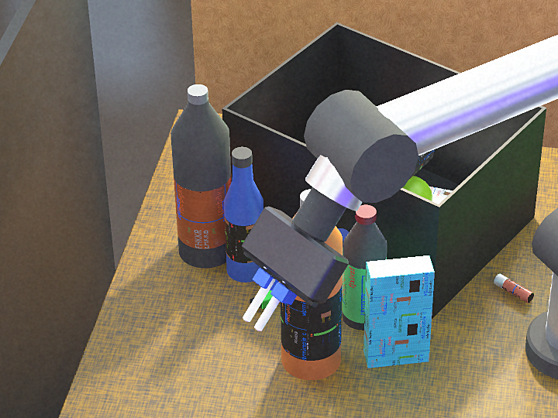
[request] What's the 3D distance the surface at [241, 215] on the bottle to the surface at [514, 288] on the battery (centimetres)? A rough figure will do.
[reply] 43
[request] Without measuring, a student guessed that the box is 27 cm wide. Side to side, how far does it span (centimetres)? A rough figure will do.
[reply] 10
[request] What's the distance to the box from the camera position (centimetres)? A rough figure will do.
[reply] 242
